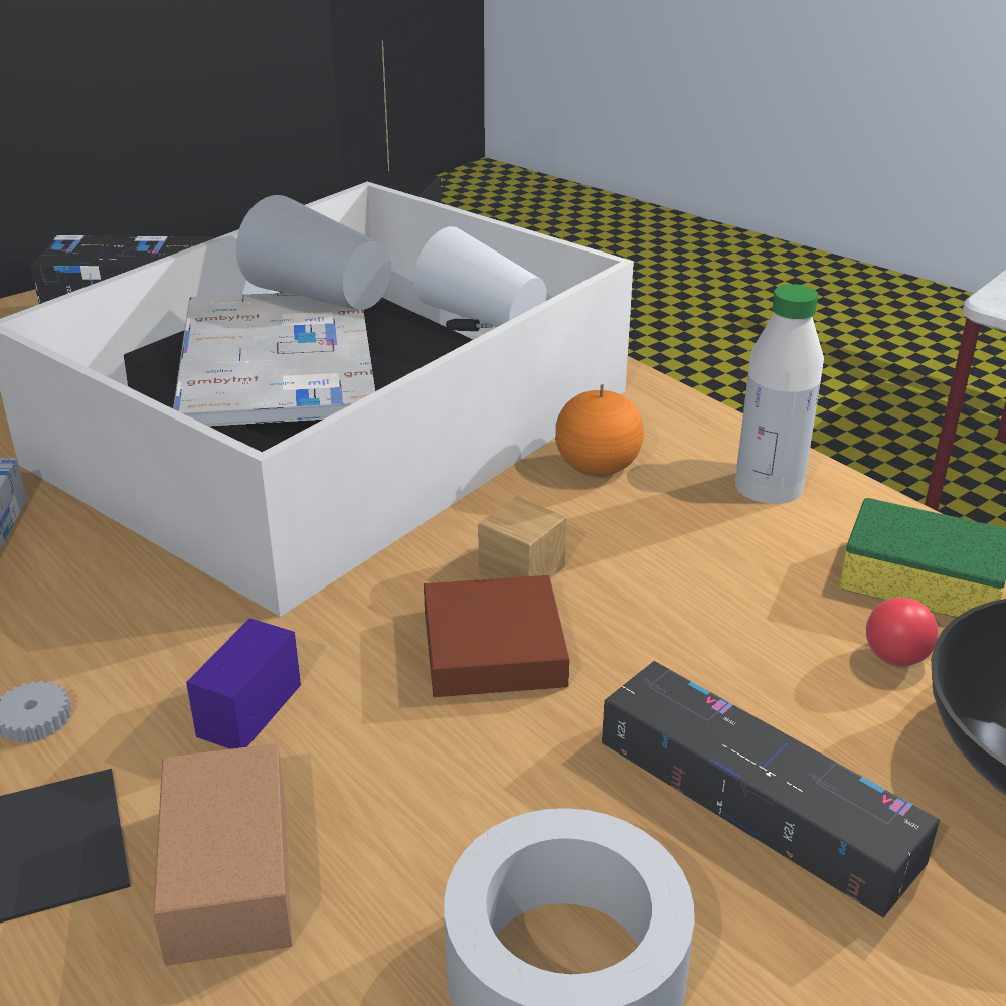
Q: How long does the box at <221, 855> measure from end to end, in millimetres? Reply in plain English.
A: That's around 107 millimeters.
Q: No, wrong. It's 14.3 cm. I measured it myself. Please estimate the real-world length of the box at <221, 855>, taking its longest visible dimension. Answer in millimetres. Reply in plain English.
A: It's 143 millimeters long.
